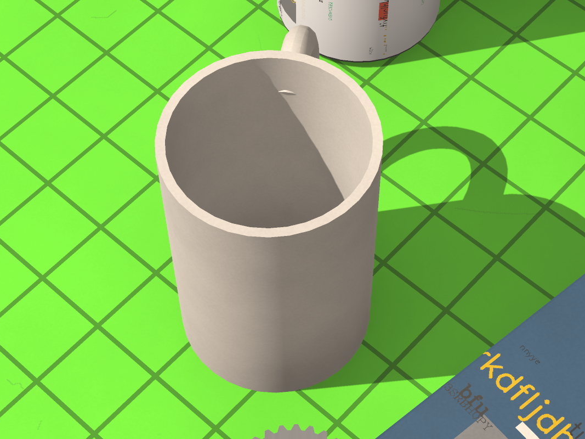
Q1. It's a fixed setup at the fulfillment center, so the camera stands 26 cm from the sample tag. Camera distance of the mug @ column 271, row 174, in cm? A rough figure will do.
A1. 48

